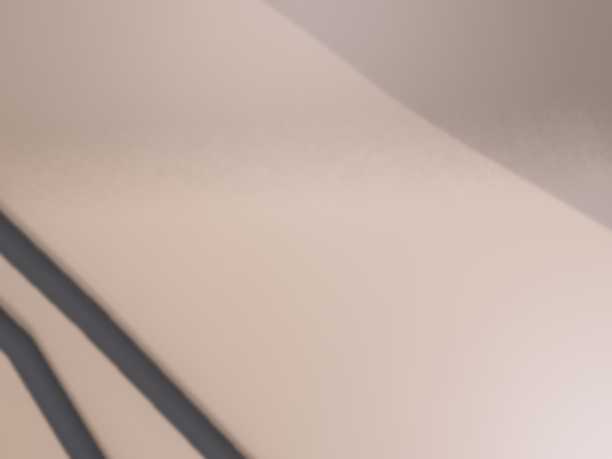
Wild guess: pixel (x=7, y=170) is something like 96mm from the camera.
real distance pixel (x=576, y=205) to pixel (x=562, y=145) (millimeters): 6
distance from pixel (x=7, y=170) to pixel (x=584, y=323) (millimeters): 57
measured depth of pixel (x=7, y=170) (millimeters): 110
